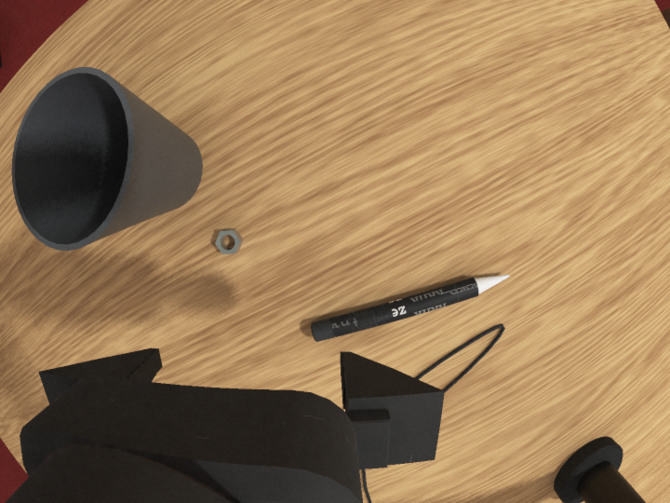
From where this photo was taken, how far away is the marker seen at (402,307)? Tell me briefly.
It's roughly 22.9 cm from the lens.
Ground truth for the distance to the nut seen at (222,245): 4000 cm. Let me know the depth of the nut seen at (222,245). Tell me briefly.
That 4000 cm doesn't fit this picture. I'd estimate 23.2 cm.
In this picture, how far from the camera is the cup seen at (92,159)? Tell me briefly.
It's about 18.2 cm away.
